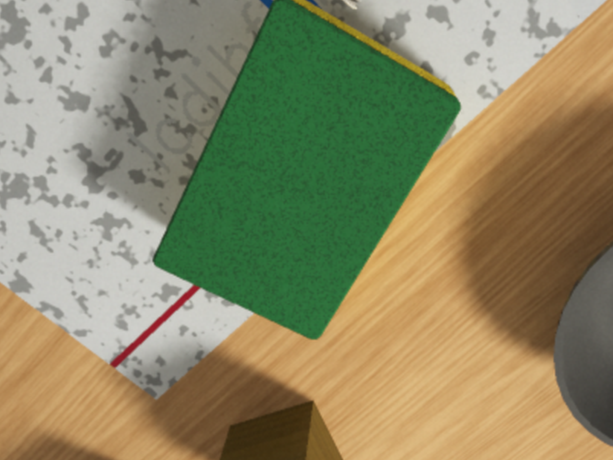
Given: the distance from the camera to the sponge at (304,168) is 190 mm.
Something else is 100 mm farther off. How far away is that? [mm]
290

